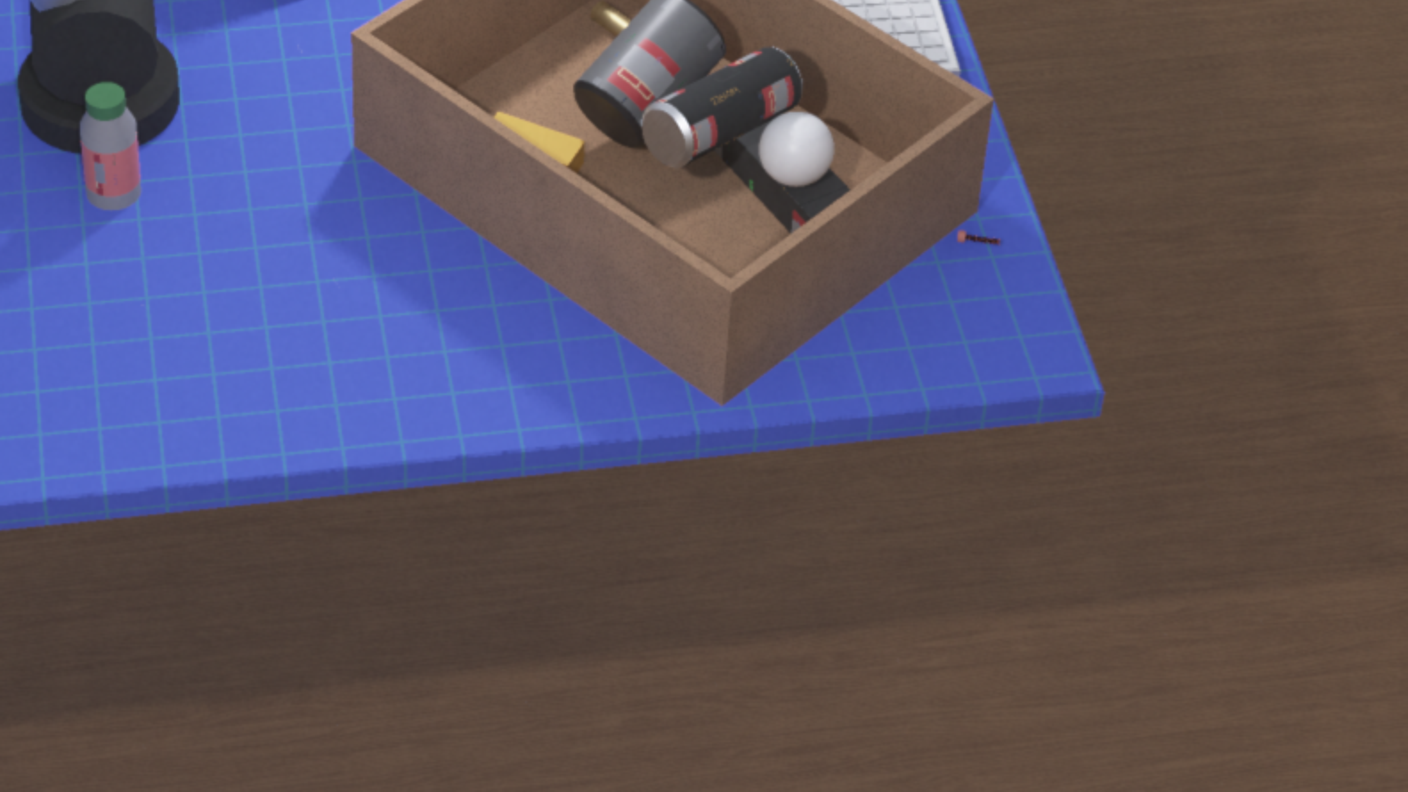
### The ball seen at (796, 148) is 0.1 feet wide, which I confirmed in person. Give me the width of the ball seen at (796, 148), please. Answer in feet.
0.1 feet

